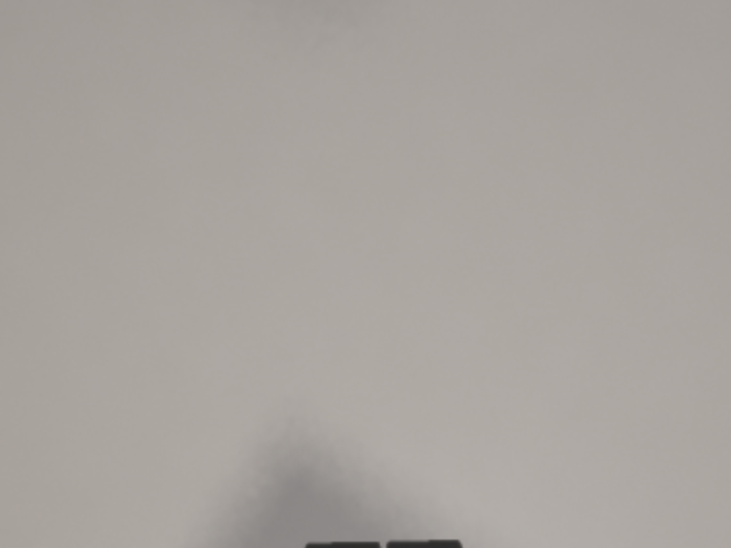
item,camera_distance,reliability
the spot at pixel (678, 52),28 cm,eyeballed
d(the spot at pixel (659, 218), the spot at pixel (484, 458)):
9 cm.
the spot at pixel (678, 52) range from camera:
32 cm.
